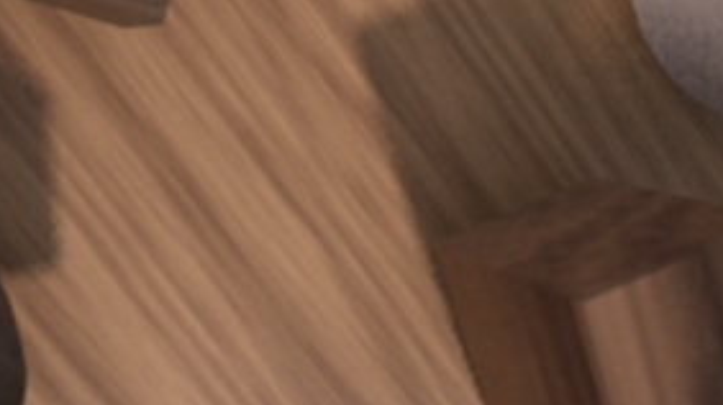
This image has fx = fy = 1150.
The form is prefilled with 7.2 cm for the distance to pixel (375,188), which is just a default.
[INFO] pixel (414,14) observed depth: 15.5 cm.
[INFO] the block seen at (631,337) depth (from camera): 12.9 cm.
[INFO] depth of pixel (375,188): 15.6 cm.
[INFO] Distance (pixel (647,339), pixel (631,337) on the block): 0.2 cm.
